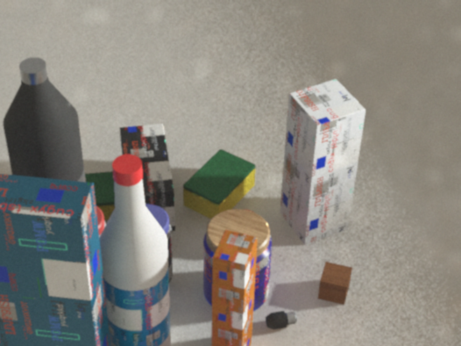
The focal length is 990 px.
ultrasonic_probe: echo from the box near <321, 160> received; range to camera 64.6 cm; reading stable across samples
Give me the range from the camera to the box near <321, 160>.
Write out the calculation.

Depth = 64.6 cm (as stated)
So the depth is 64.6 cm.
